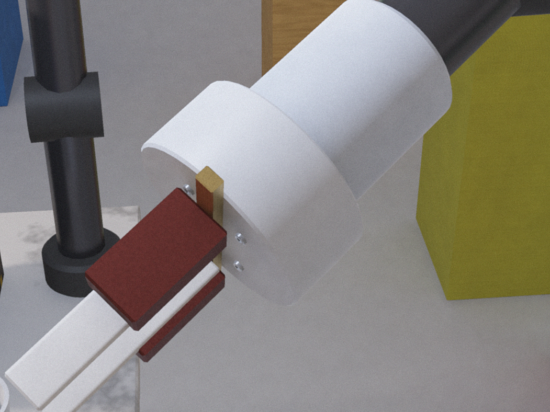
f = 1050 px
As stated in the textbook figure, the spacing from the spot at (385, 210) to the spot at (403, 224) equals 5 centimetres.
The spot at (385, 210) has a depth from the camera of 184 centimetres.
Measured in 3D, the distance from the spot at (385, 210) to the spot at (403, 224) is 5 centimetres.
